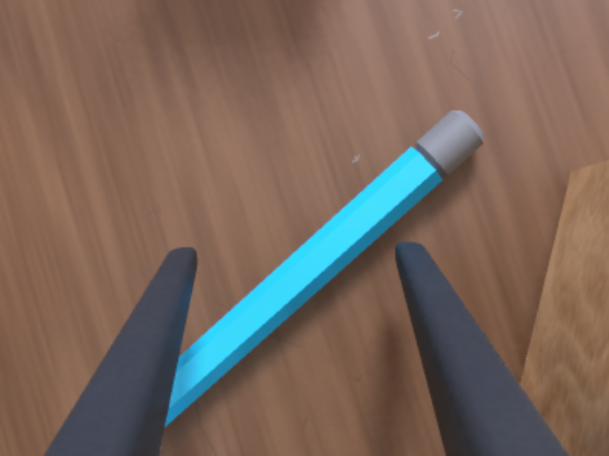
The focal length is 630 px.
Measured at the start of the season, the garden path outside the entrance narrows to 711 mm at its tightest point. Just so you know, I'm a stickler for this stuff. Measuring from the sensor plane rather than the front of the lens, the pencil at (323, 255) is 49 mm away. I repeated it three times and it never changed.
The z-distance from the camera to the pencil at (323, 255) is 49 mm.
